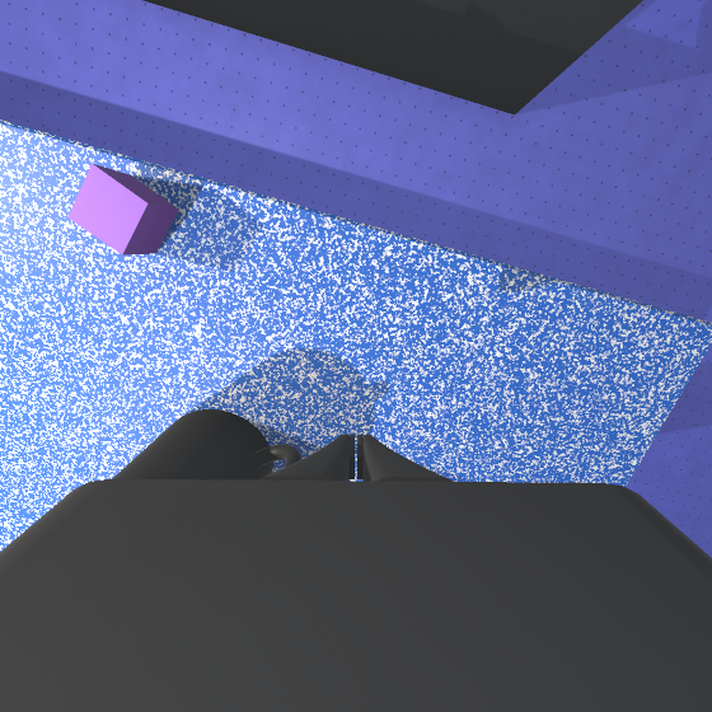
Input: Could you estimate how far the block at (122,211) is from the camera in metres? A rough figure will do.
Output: The camera is 0.18 m from the block at (122,211).
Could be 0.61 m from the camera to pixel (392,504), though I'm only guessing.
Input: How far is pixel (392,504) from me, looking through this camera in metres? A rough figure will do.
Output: Approximately 0.08 m.
